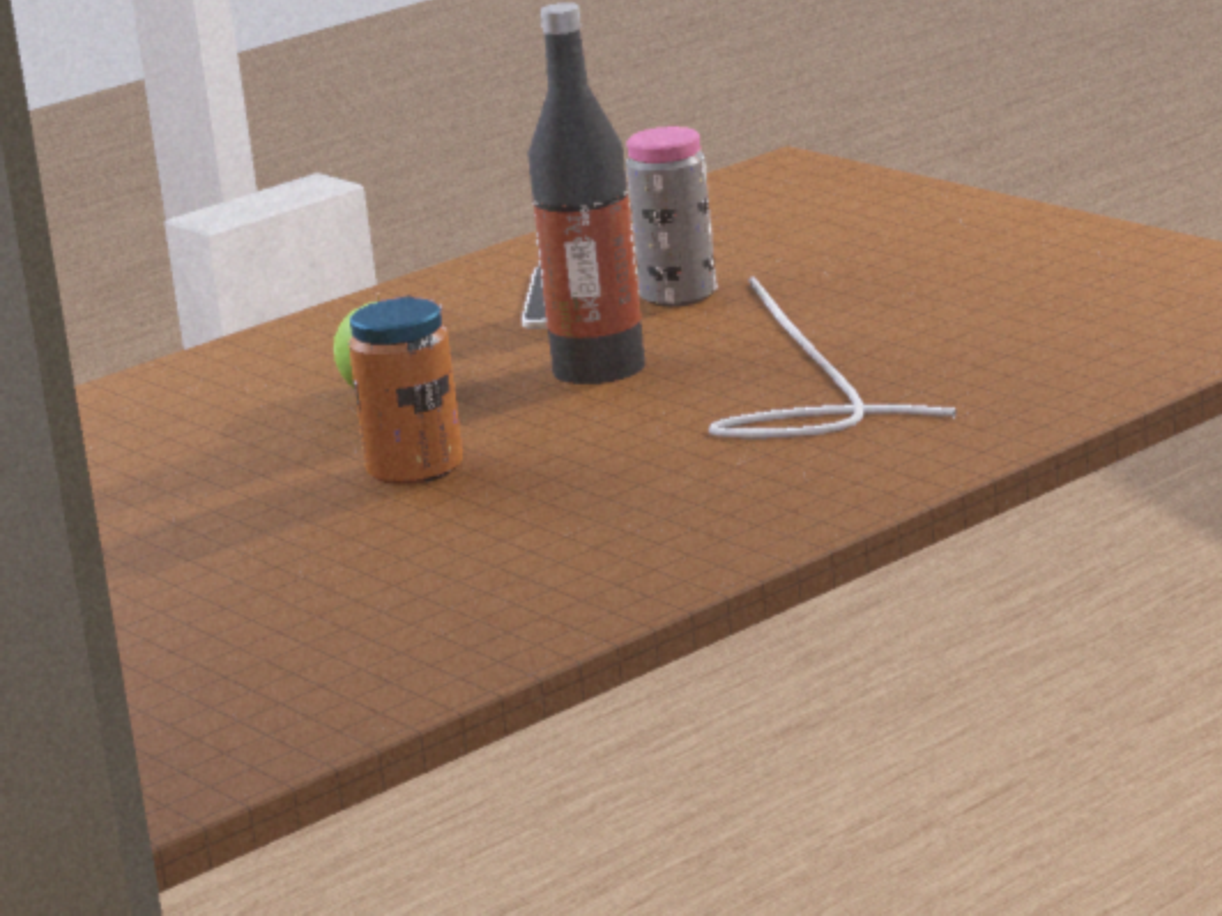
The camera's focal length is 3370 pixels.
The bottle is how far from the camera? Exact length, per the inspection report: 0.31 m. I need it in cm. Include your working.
Physical size = 31.0 cm, as given
Edge pixels: (559, 6), (600, 383)
Apparent size = sqrt((600 - 559)^2 + (383 - 6)^2) = 379 px
Distance = focal length * physical size / apparent size = 3370 * 31.0 / 379 = 275.6 cm
